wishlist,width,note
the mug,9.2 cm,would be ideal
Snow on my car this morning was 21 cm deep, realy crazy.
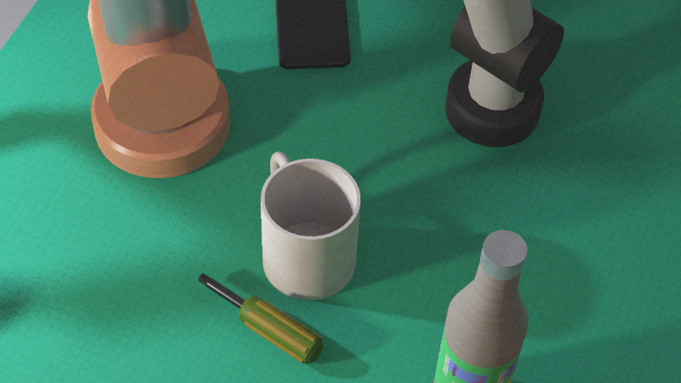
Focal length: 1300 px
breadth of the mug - 8 cm
